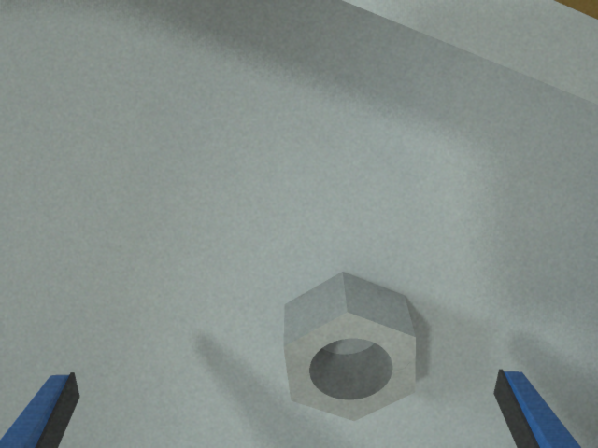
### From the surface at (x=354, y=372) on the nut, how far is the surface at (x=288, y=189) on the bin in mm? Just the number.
55

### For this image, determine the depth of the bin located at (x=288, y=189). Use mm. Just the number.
137

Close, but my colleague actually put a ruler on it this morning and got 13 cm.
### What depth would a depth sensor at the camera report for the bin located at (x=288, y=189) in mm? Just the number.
130

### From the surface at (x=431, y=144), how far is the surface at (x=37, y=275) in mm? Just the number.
99

